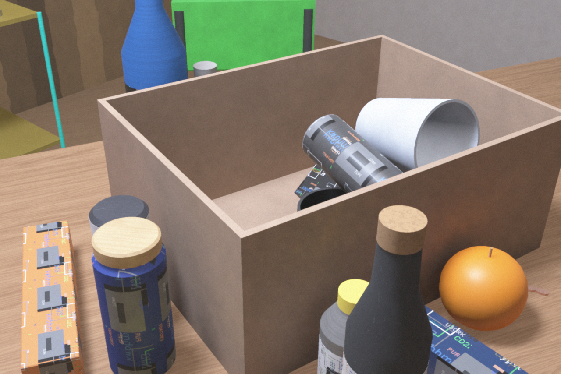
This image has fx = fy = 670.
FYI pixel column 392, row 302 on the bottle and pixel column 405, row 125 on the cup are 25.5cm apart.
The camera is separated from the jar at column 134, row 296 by 51.6cm.
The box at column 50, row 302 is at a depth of 59.9cm.
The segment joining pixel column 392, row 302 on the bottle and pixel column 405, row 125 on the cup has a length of 25.5cm.
